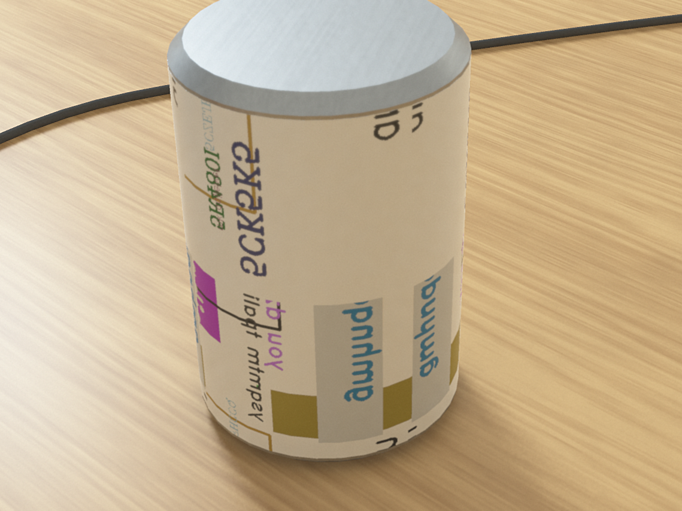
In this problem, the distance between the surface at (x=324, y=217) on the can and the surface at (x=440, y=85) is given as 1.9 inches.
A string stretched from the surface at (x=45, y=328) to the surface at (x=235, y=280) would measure 5 inches.
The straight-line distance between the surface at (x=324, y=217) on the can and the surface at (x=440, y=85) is 1.9 inches.
